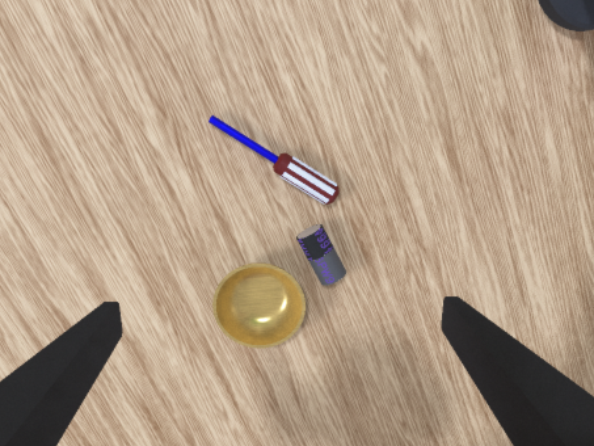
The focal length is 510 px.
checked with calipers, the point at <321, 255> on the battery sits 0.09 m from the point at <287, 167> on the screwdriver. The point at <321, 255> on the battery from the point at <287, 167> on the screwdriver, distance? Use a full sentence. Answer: A straight line from the point at <321, 255> on the battery to the point at <287, 167> on the screwdriver would be 0.09 m long.
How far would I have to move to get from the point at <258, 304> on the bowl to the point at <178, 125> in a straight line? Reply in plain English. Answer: Straight-line distance, the point at <258, 304> on the bowl to the point at <178, 125>: 0.196 m.
